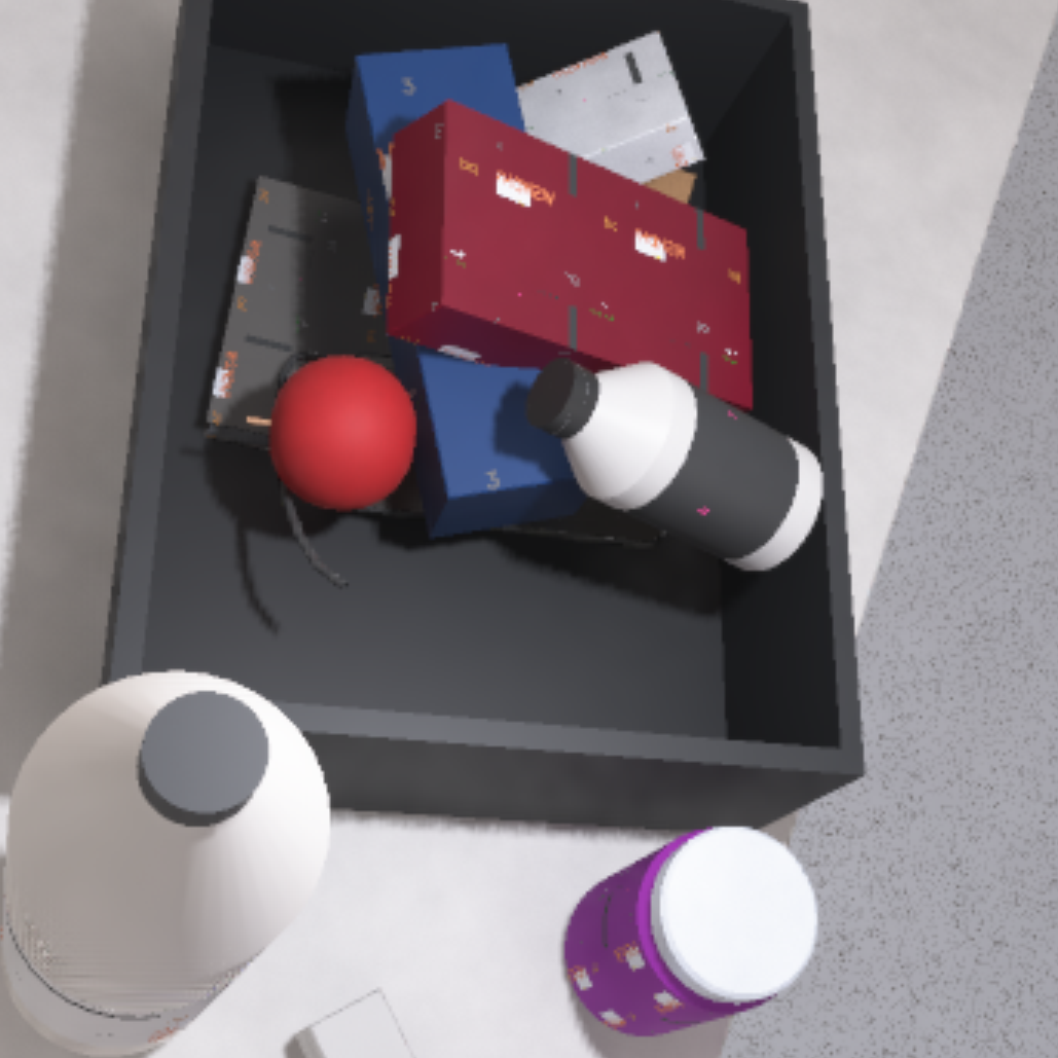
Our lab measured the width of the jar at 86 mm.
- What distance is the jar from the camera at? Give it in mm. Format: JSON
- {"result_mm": 796}
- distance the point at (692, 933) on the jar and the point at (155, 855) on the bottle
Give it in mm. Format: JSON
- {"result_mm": 340}
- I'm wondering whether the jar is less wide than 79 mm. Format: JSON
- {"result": false}
